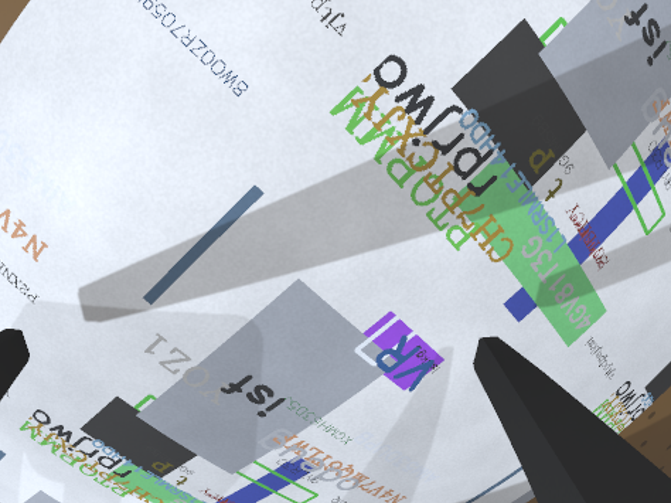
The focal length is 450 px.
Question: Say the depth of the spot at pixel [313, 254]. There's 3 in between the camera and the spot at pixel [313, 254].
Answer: 3 in

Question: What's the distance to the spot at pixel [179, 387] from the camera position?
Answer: 3 in

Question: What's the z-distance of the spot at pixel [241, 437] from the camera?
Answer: 4 in

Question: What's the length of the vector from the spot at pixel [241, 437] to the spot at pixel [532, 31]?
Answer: 4 in

